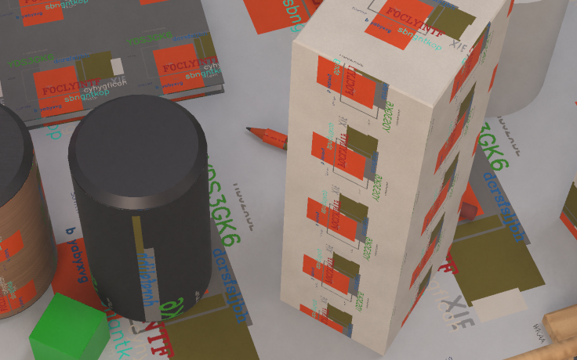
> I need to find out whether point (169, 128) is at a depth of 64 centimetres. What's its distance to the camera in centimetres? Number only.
64.1
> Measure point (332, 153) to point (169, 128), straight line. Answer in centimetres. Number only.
9.1
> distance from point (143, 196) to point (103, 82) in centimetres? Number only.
19.2
